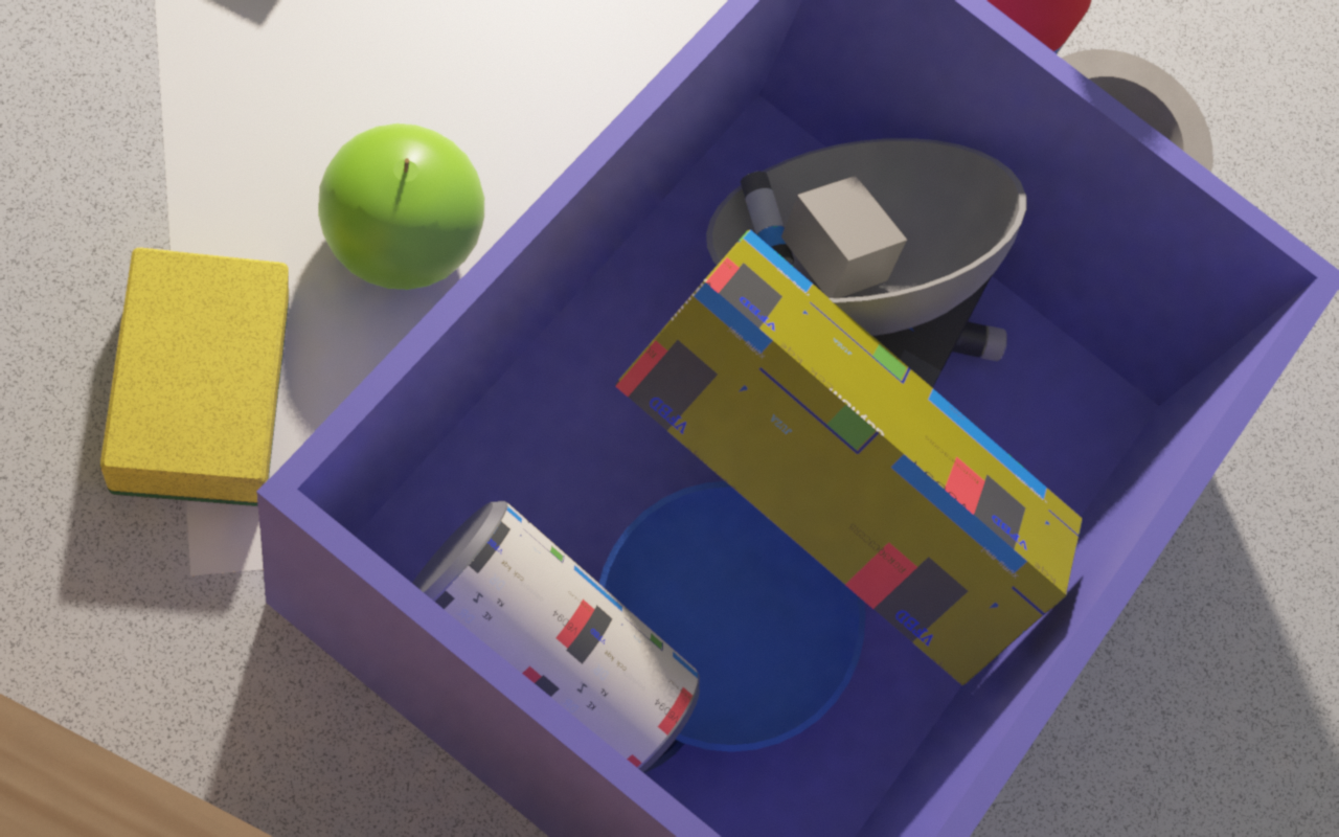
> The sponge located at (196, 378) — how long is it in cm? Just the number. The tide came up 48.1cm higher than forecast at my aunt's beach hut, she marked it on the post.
11.9
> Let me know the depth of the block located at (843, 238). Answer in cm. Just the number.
85.5
